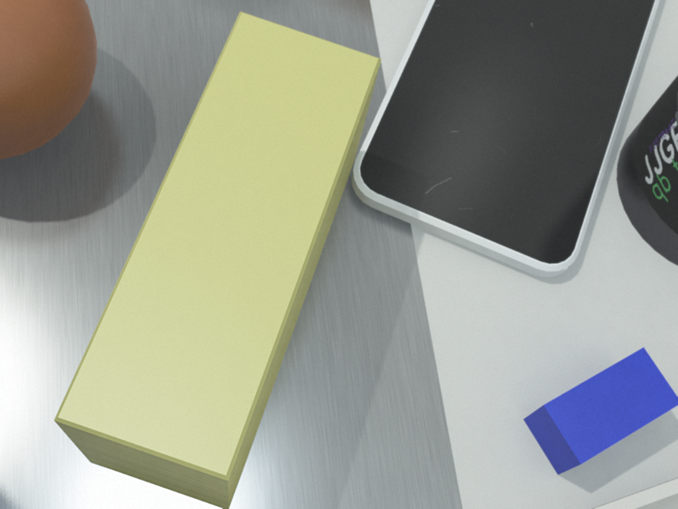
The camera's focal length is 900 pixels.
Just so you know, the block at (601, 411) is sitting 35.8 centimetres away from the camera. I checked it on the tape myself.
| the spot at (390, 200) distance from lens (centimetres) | 40 |
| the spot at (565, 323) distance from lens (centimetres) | 40 |
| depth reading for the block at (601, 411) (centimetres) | 35.8 |
